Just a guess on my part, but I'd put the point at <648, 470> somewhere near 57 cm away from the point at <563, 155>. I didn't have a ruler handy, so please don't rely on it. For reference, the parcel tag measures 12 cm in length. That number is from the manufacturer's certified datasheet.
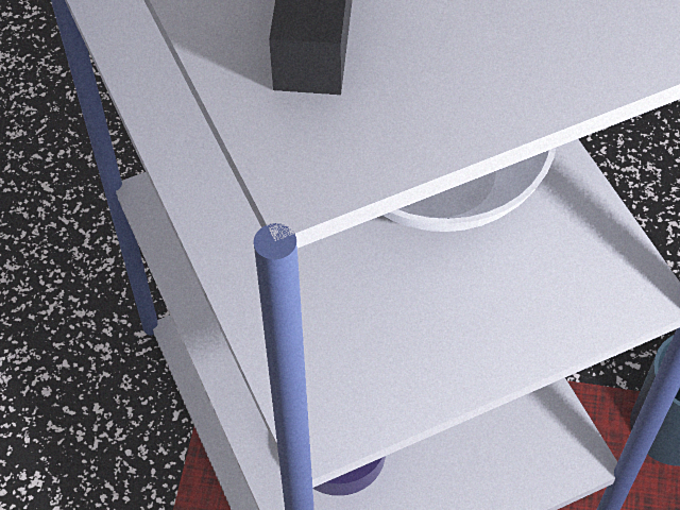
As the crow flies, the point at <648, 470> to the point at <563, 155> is 43 cm.
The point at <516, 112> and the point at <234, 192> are 26 cm apart.
